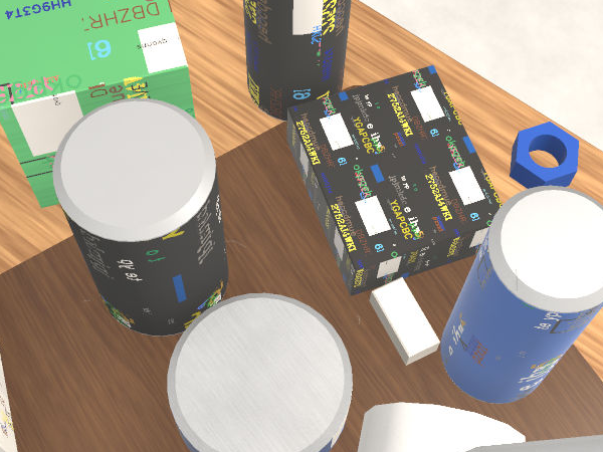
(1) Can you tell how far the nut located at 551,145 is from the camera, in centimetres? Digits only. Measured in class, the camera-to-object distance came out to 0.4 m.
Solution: 40
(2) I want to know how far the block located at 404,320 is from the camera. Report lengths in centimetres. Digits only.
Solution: 36.1
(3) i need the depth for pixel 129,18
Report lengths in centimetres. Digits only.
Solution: 34.1
